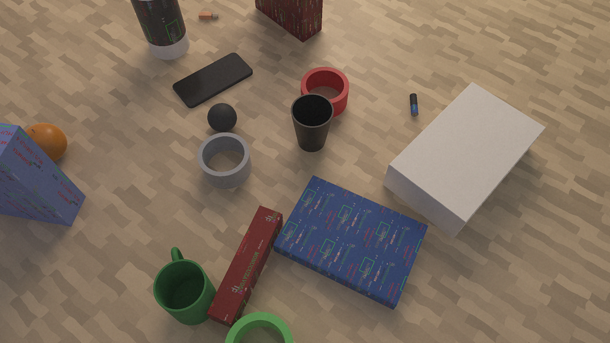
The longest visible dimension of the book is 21.6 centimeters.
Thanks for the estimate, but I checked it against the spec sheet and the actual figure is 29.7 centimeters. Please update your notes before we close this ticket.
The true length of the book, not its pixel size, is 29.7 centimeters.
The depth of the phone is 128.4 centimeters.
